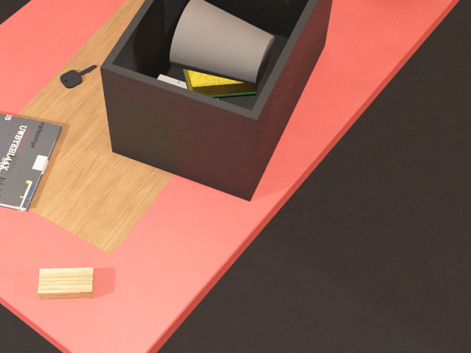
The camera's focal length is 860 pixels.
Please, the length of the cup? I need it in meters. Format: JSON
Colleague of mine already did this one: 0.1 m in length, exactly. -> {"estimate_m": 0.1}
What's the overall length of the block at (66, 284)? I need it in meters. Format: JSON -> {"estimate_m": 0.055}
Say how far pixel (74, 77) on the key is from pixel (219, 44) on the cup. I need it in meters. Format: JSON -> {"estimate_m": 0.239}
